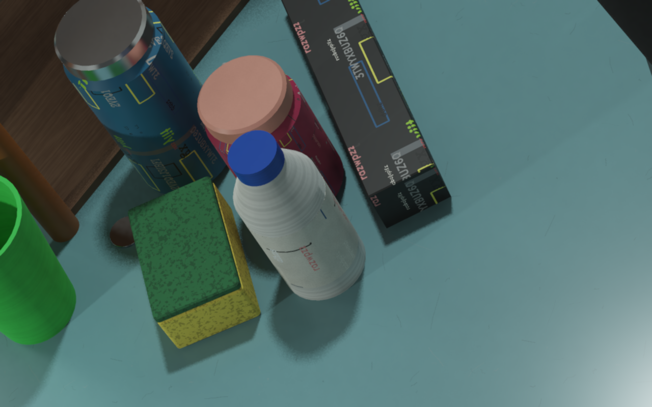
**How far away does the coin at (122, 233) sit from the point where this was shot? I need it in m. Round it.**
Depth: 1.4 m.

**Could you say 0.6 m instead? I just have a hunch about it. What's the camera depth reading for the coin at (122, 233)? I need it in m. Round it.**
Estimated at 1.4 m.

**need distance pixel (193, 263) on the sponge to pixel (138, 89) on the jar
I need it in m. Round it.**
About 0.1 m apart.

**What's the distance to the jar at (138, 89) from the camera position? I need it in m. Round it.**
1.3 m, roughly.

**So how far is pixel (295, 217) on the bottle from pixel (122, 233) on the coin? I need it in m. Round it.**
~0.2 m

